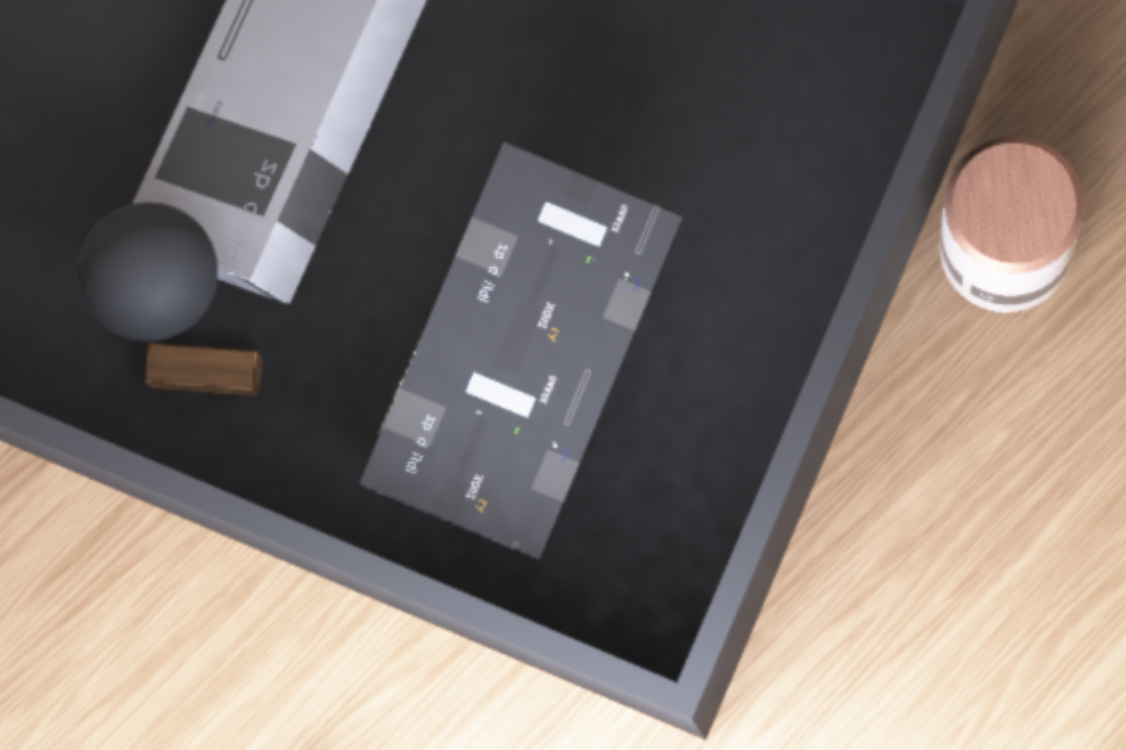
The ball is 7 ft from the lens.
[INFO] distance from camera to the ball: 7 ft
